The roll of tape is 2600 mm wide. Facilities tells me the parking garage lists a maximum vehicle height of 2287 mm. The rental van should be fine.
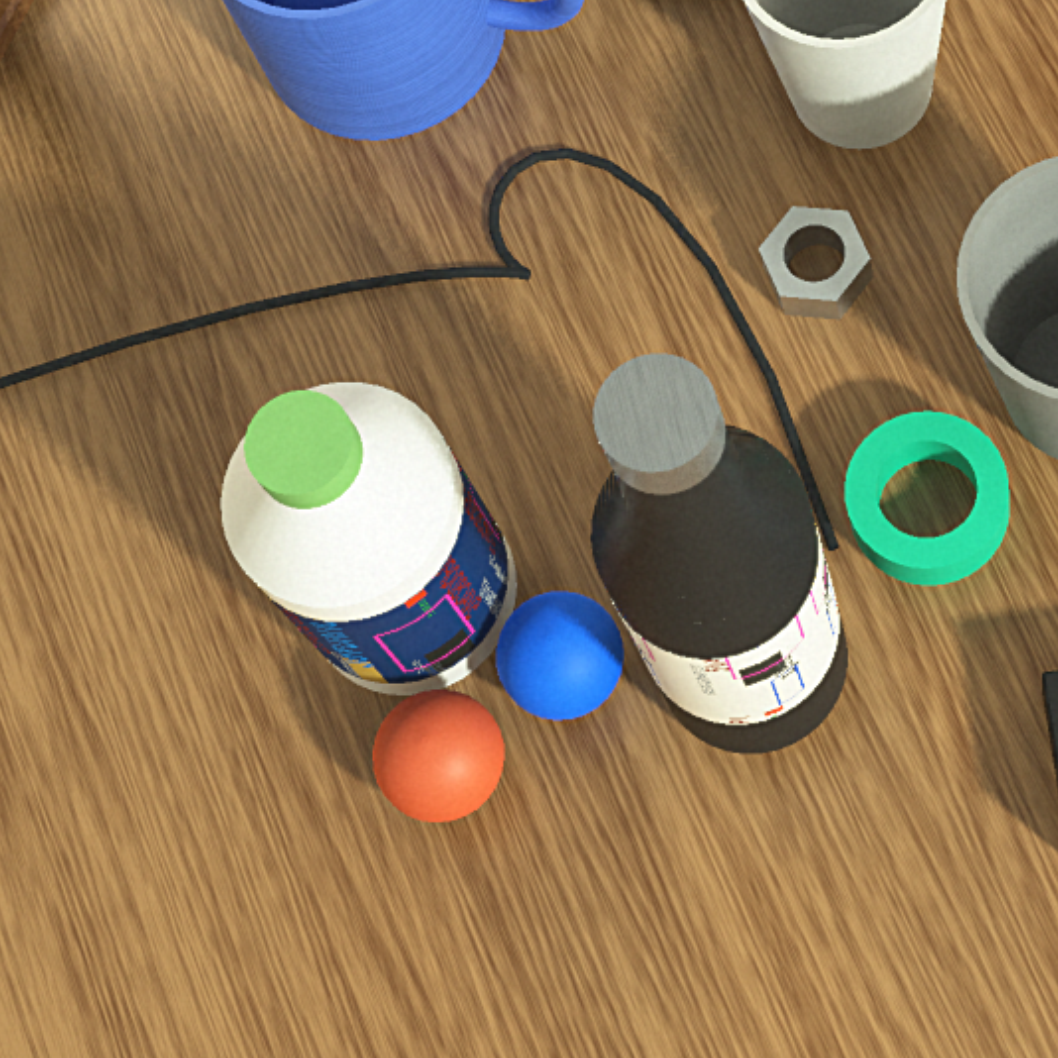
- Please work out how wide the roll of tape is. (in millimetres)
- I think there's been a mix-up: it looks like 50 mm, not 2600 mm.
